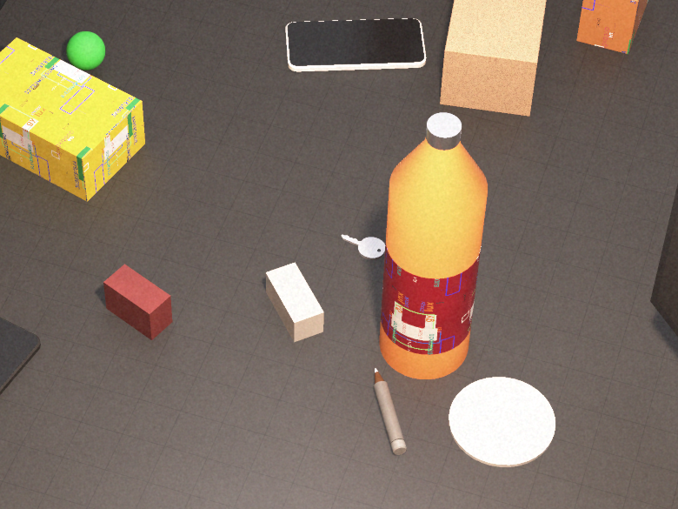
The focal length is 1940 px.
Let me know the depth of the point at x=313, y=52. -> 7.1 ft.
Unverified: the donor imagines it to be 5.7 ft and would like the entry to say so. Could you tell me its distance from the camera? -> 7.1 ft.
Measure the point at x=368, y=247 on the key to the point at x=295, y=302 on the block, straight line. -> 0.4 ft.
